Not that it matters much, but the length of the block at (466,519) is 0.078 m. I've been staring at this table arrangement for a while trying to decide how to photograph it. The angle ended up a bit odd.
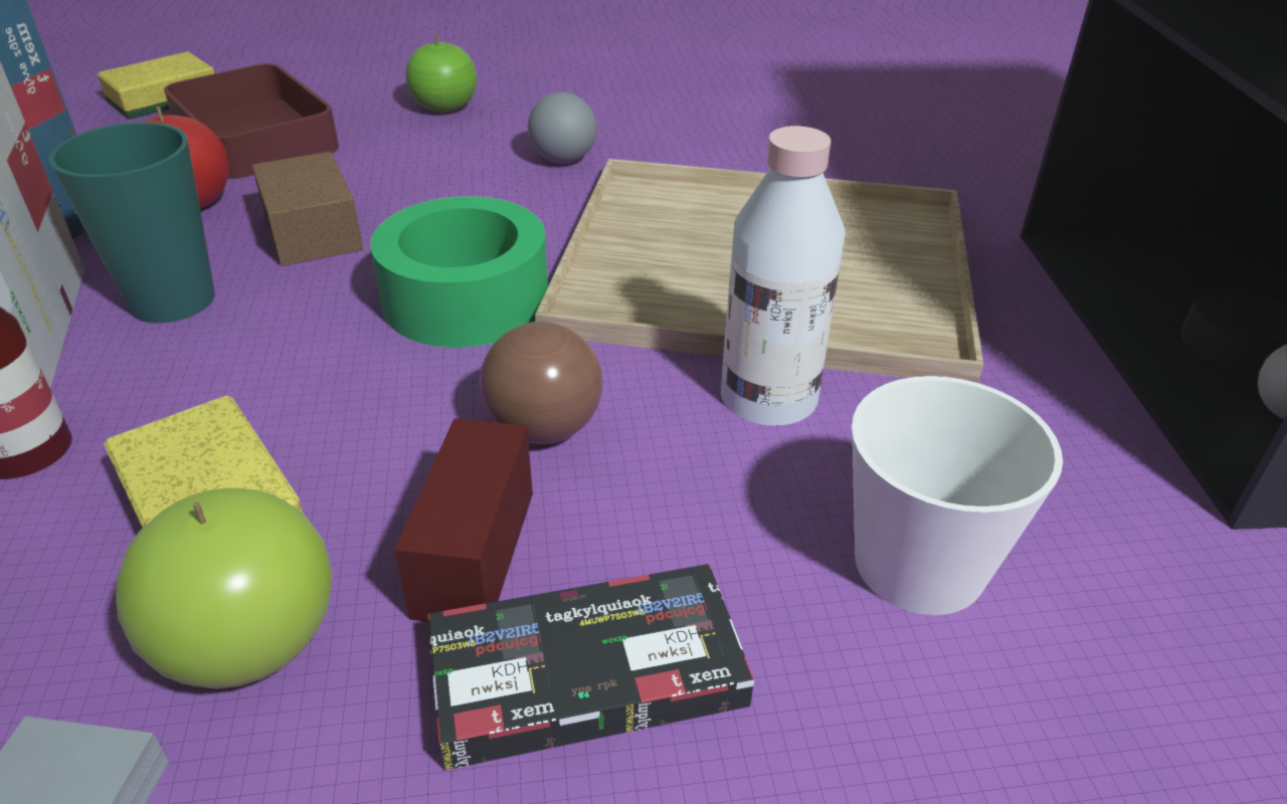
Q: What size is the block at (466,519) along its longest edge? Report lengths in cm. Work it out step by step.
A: True span = 7.8 cm (from the question)
There's nothing to calculate: the length is 7.8 cm.
